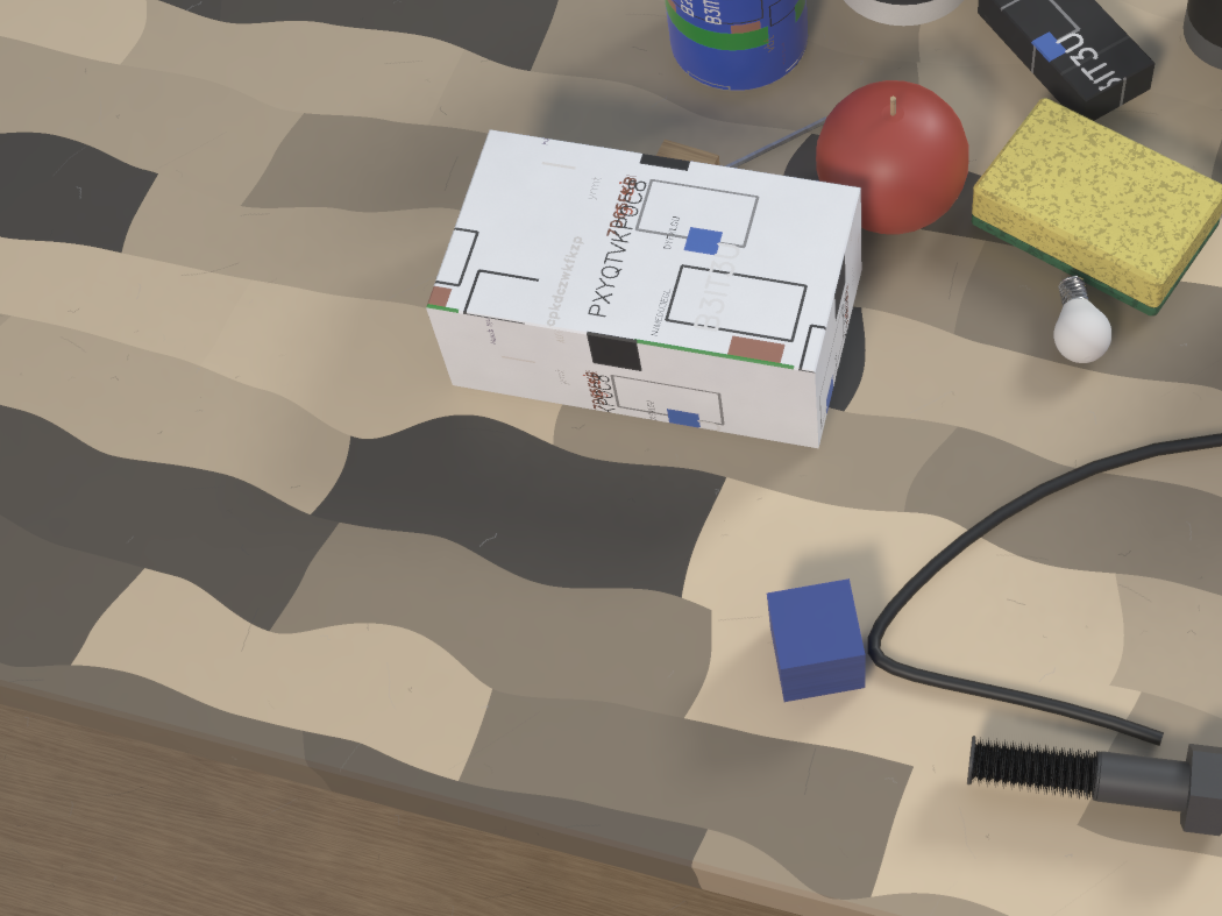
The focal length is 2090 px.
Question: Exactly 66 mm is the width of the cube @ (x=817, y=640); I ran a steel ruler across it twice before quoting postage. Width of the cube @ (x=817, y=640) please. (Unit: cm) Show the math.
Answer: Real size ≈ 6.6 cm (your figure)
Answer: 6.6 cm
